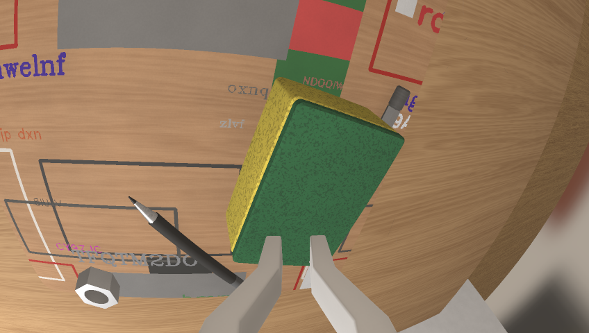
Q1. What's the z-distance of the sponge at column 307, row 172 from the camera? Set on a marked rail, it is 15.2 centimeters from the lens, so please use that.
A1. 15.2 centimeters

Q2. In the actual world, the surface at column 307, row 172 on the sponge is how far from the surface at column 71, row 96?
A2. 15.1 centimeters

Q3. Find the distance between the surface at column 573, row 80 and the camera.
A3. 186.7 centimeters

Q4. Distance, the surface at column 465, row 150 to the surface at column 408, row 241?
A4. 12.9 centimeters

